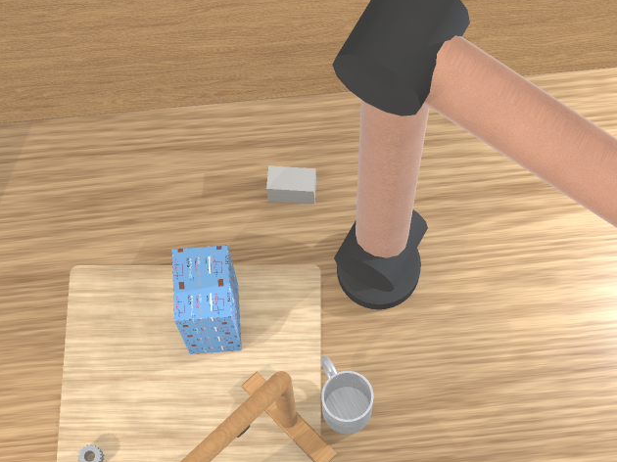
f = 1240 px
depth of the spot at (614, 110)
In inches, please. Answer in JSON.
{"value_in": 73}
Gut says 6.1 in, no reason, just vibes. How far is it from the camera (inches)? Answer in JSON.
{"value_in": 73}
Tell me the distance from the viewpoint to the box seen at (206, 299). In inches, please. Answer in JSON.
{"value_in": 62.3}
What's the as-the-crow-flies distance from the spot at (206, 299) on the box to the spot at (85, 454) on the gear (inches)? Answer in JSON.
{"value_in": 11.6}
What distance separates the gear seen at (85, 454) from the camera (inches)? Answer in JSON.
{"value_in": 66.1}
